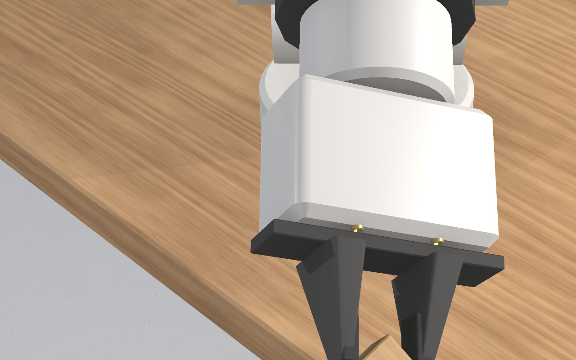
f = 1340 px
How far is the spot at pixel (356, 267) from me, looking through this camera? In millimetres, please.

about 498 millimeters

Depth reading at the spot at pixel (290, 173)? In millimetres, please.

about 503 millimeters

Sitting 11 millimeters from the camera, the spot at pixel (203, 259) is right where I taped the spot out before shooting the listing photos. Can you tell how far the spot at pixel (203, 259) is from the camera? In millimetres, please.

That 11 millimeters doesn't fit this picture. I'd estimate 799 millimeters.

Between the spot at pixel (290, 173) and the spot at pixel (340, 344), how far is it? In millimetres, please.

about 66 millimeters

